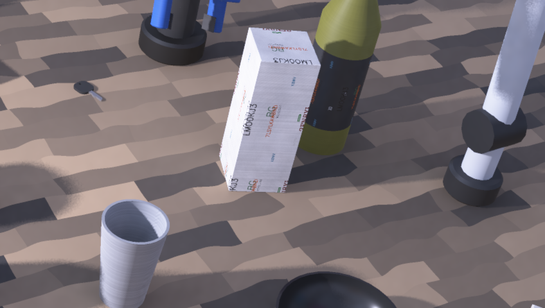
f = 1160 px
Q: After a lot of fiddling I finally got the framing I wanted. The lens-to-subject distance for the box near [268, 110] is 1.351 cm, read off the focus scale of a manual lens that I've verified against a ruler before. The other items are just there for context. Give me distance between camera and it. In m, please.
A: It looks closer to 1.351 meters, so I'd double-check that 1.351 cm.
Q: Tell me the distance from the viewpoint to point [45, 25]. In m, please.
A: About 1.625 meters from the camera.
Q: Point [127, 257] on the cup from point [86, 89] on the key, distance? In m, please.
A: Around 0.412 meters, point to point.
